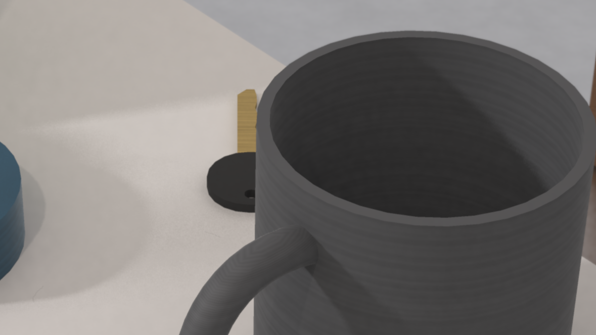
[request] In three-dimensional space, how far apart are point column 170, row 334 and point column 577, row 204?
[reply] 12.3 cm
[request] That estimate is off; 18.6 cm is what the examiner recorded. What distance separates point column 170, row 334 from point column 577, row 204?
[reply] 18.6 cm
